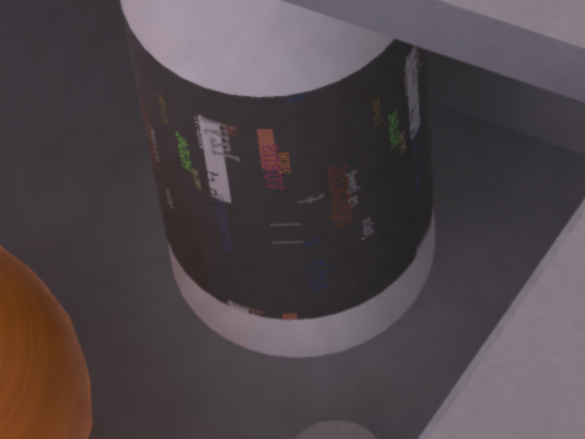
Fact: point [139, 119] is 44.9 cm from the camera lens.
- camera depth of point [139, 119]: 44.9 cm.
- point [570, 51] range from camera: 19.6 cm.
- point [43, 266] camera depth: 43.7 cm.
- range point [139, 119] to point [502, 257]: 5.8 cm.
